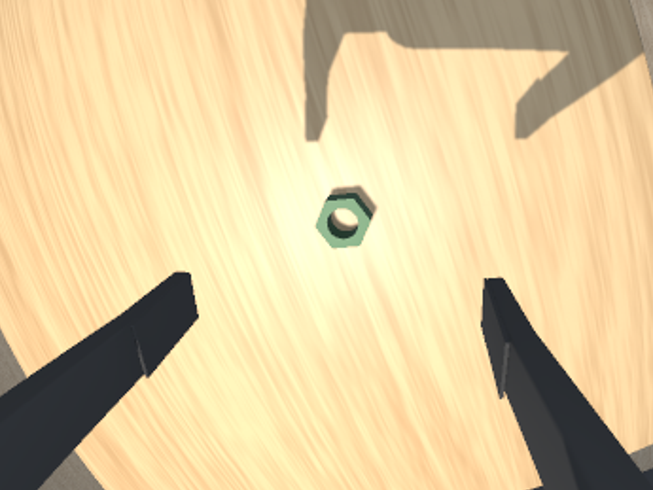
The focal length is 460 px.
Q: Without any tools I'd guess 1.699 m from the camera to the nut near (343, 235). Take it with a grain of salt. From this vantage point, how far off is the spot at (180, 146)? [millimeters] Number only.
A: 253
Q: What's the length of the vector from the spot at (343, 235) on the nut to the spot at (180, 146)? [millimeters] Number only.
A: 106
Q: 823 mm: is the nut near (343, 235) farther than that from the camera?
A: No.
